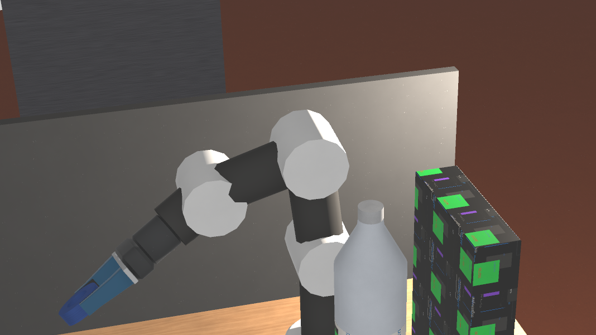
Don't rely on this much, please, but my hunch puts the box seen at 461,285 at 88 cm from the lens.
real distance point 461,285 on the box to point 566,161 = 268 cm
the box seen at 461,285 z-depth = 120 cm
